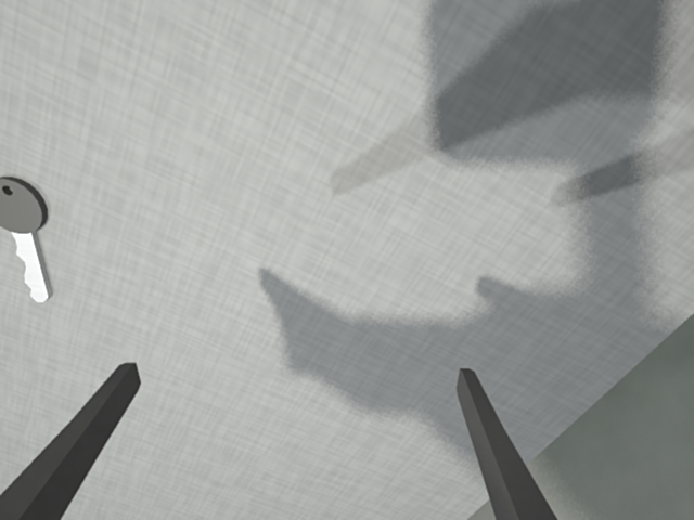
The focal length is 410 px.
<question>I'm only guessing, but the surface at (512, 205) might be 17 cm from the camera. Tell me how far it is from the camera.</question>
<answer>15.5 cm</answer>
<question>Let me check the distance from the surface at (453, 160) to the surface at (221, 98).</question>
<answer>8.4 cm</answer>
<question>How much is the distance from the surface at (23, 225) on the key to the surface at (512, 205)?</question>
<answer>19.1 cm</answer>
